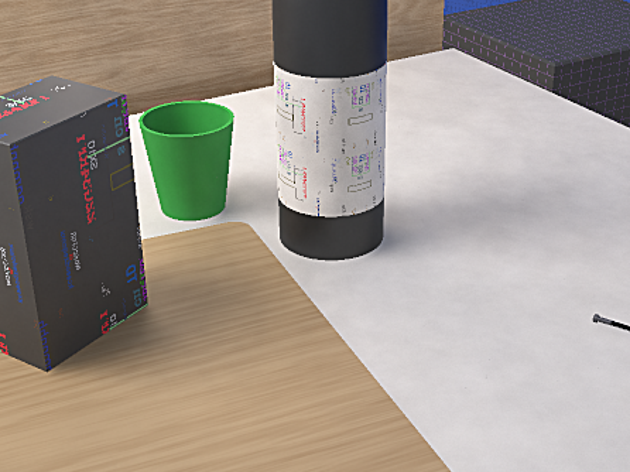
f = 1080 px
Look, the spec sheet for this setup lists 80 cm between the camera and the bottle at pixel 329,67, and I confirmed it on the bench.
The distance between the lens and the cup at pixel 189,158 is 91 cm.
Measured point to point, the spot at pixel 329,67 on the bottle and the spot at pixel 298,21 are 4 cm apart.
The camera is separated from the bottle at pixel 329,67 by 80 cm.
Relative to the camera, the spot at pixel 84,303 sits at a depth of 75 cm.
